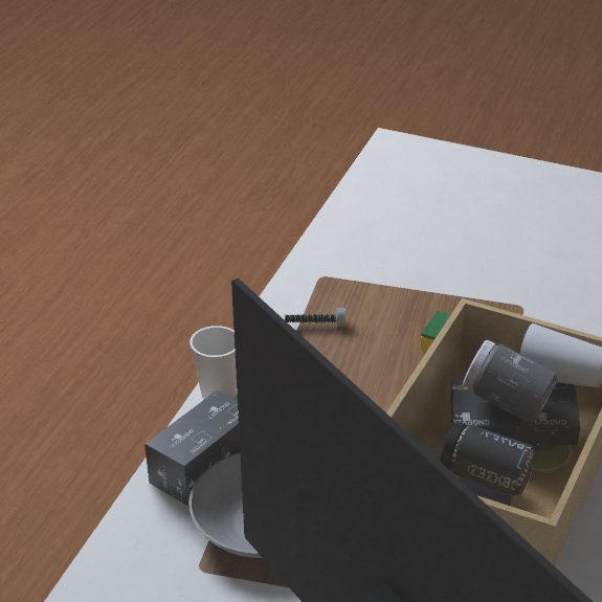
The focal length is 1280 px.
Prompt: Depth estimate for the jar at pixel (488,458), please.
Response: It's about 1.61 m away.

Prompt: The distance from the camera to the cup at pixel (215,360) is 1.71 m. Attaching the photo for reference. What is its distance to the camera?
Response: It's 1.71 m, as stated.

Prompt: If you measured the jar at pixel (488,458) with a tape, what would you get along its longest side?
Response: 0.11 m.

